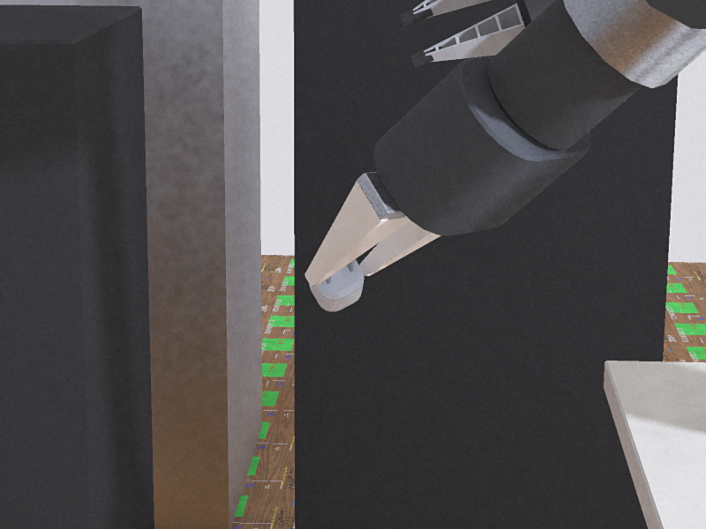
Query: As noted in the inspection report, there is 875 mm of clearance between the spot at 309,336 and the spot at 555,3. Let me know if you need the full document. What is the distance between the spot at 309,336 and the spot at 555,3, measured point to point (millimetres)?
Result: Straight line: 875 mm.
